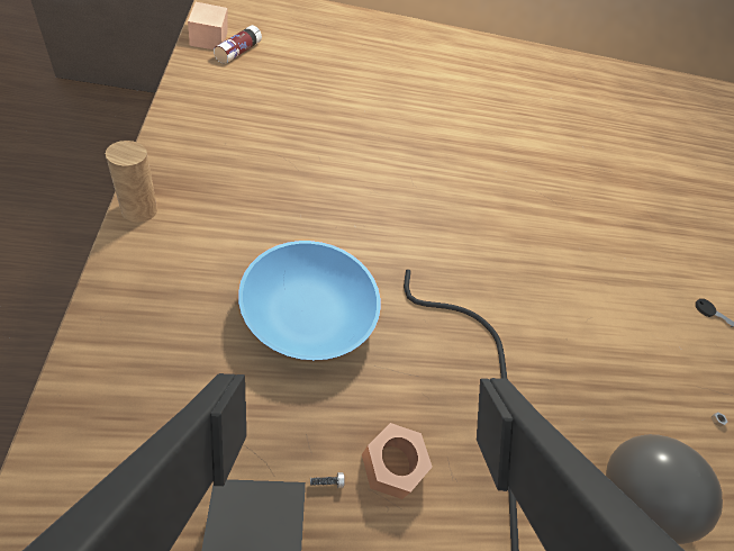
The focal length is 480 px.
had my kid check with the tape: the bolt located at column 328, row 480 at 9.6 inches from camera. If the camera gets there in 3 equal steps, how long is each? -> 3.2 inches
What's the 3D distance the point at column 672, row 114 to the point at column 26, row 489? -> 27.6 inches
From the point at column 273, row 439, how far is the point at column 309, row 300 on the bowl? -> 3.5 inches
